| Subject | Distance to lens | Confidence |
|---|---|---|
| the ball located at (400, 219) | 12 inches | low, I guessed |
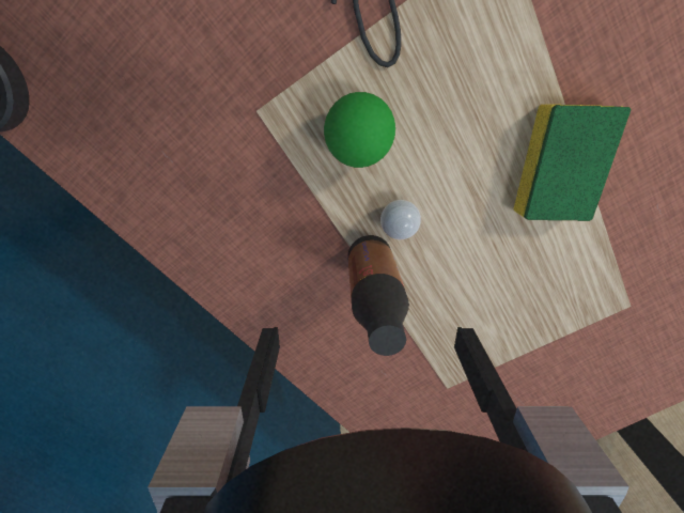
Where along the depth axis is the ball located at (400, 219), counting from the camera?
about 14 inches
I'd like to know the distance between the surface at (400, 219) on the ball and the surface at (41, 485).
about 20 inches
